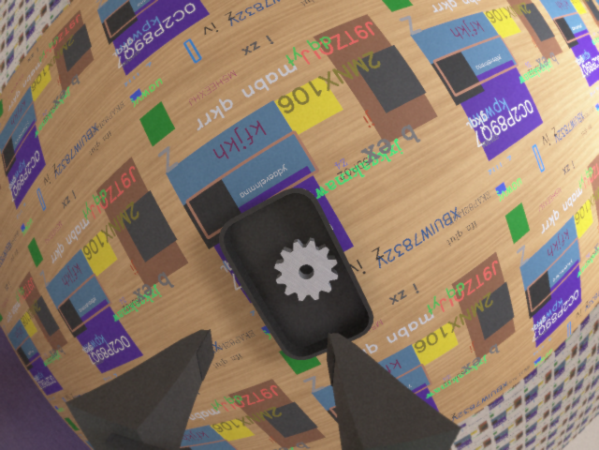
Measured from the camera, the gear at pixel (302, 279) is 238 mm away.
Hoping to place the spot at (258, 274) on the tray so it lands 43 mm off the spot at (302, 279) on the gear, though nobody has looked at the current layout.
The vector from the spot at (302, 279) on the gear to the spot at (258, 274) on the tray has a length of 45 mm.
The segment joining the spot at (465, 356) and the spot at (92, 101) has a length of 551 mm.
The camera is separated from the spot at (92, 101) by 237 mm.
